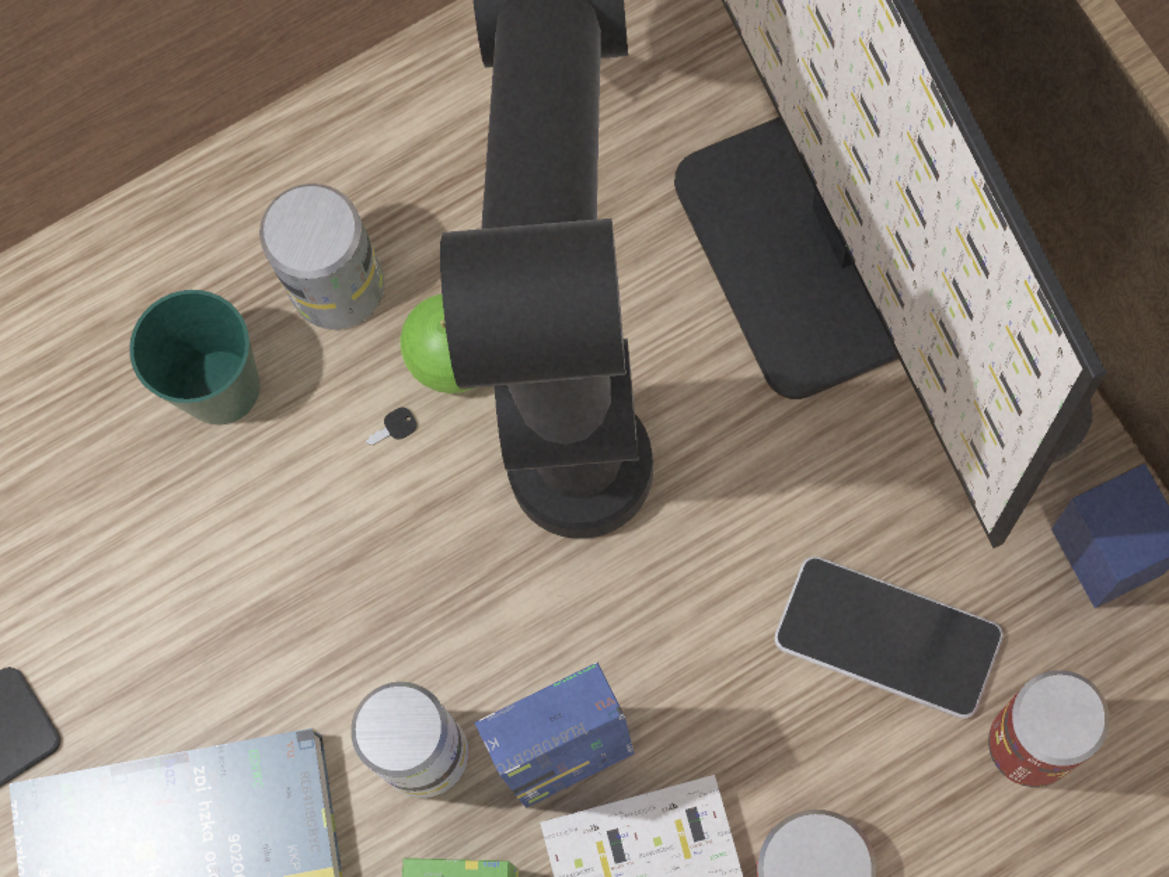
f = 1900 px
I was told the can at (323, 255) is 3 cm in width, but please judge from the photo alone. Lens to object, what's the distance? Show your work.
Physical size ~ 7.0 cm
Endpoints: (280, 278), (366, 235)
Size in the image = sqrt((366 - 280)**2 + (278 - 235)**2) = 96 px
Depth = focal length * physical size / size in the image = 1900 * 7.0 / 96 = 138.5 cm
